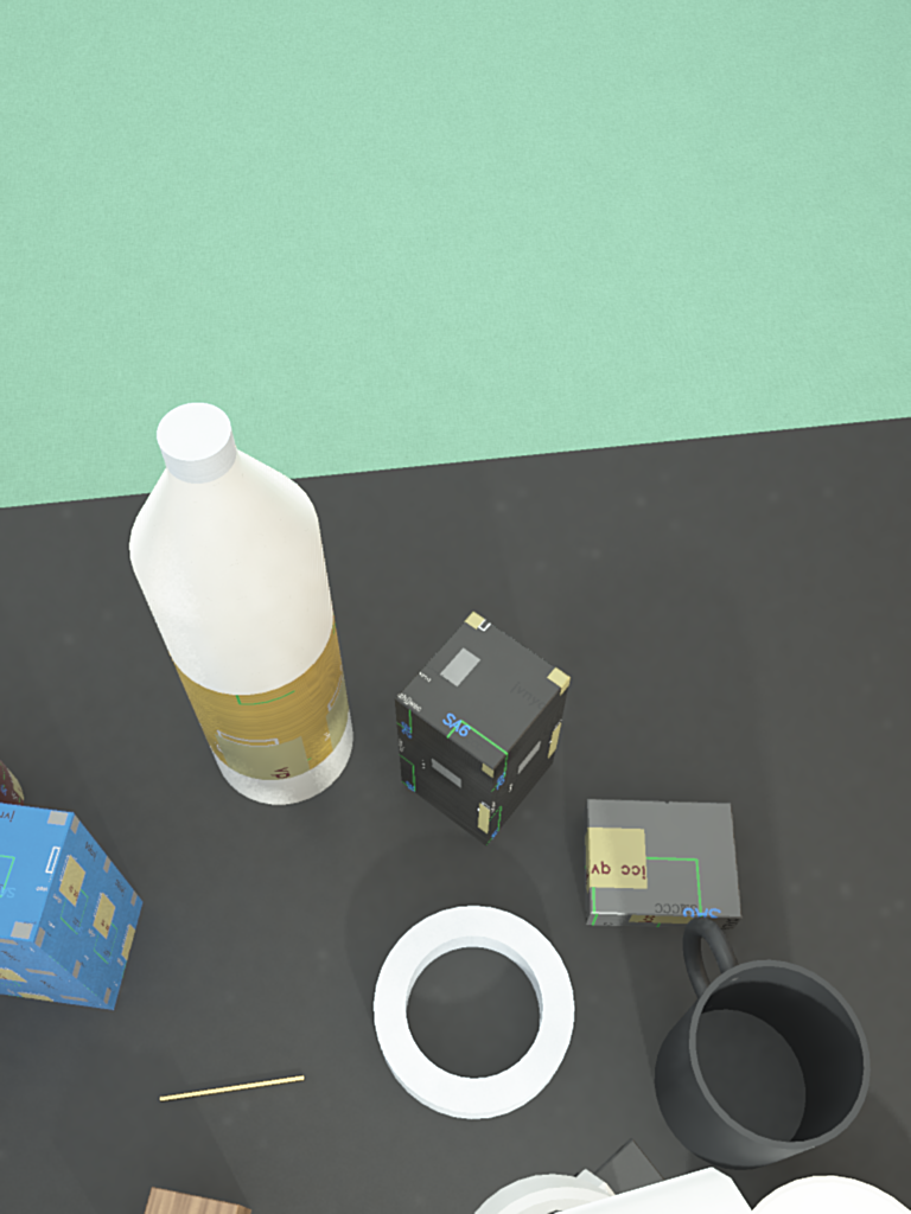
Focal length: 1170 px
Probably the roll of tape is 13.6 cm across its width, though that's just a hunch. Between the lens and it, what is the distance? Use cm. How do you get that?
Real span: about 10.9 cm
Edges: (384, 967), (563, 1057)
Span in pixels = sqrt((563 - 384)^2 + (1057 - 967)^2) = 200 px
Distance = focal length * real span / span in pixels = 1170 * 10.9 / 200 = 63.8 cm
